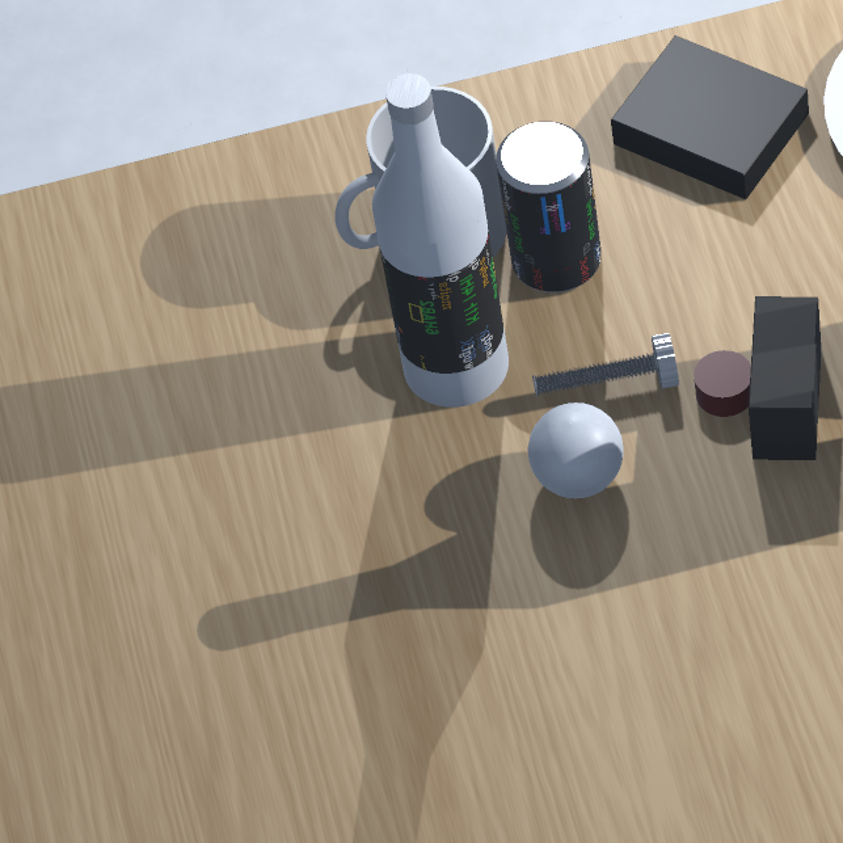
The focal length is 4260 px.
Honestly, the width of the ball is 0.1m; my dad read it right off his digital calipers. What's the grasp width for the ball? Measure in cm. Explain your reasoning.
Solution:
True span = 10.0 cm (given)
Answer: 10.0 cm
